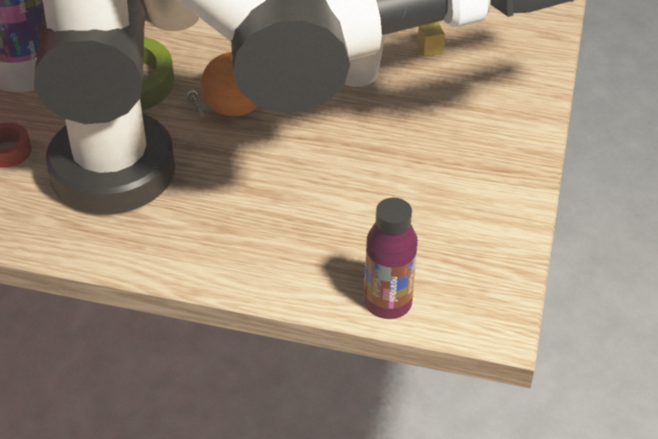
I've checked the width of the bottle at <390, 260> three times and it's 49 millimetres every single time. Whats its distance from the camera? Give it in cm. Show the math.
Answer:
Physical span: about 4.9 cm (as stated)
Edge pixels: (366, 257), (415, 259)
Span in the image = sqrt((415 - 366)^2 + (259 - 257)^2) = 49 px
Focal length: about 1130 px
Depth = focal length * physical span / span in the image = 1130 * 4.9 / 49 = 113.0 cm
